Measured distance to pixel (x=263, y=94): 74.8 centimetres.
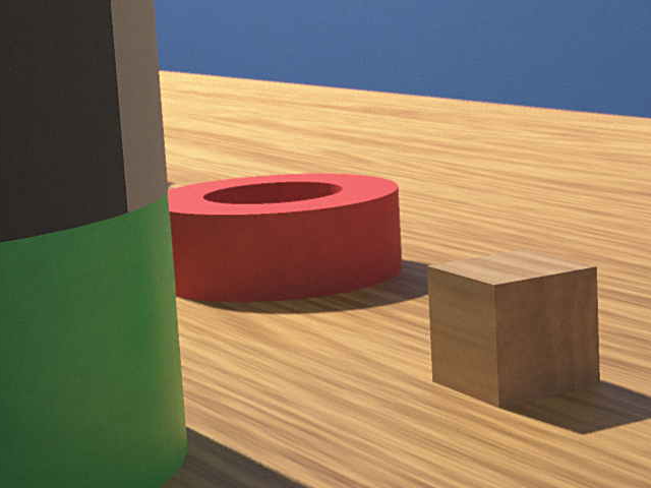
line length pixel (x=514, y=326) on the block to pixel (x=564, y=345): 1 centimetre
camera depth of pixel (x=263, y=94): 74.8 centimetres
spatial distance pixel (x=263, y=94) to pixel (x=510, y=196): 34.1 centimetres
